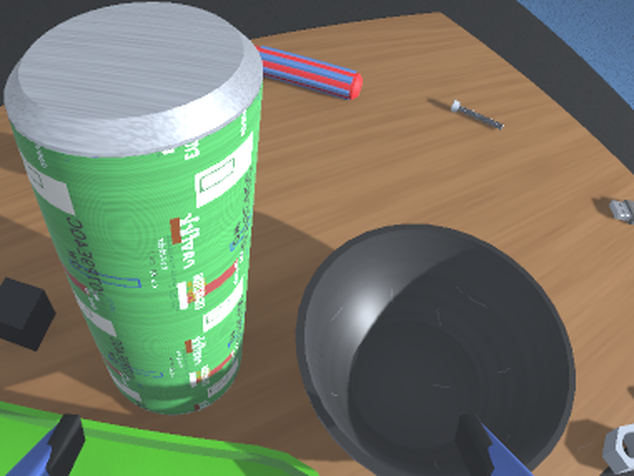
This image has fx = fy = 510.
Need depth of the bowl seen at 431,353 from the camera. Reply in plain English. Seen from the camera, the bowl seen at 431,353 lies at a depth of 20.8 cm.
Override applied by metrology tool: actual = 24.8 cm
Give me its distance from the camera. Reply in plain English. The z-distance from the camera to the bowl seen at 431,353 is 24.8 cm.
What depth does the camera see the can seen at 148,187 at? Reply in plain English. The distance between the lens and the can seen at 148,187 is 10.2 cm.
